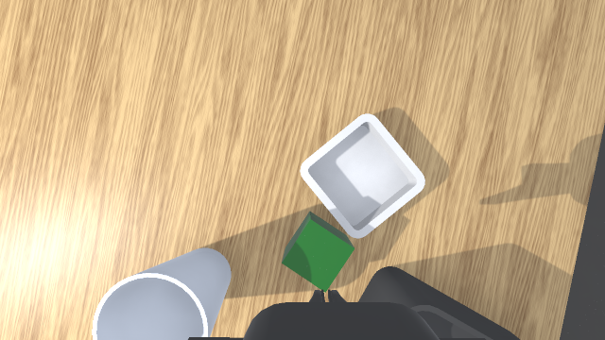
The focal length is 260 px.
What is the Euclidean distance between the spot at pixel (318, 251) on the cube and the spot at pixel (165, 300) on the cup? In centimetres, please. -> 15.3 cm
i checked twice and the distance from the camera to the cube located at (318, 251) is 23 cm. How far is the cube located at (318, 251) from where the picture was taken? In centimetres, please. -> 23 cm
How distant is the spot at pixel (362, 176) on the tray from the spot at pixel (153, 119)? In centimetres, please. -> 22.8 cm
